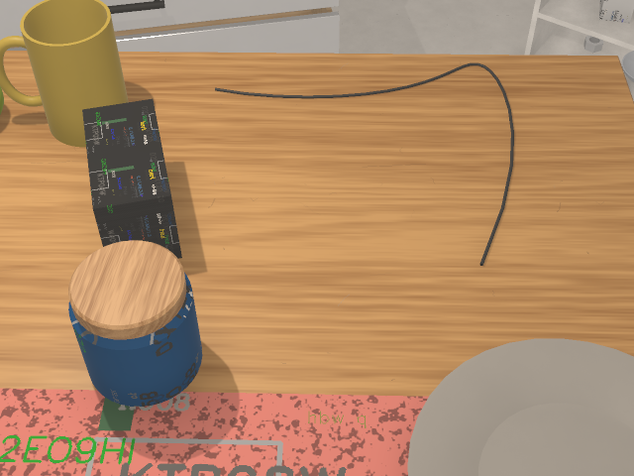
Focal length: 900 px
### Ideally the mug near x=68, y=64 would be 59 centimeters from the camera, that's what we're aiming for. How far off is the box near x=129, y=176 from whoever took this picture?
71.4 centimeters

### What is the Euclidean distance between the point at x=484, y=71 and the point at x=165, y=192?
39.1 centimeters

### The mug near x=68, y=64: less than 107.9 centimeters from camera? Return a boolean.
true

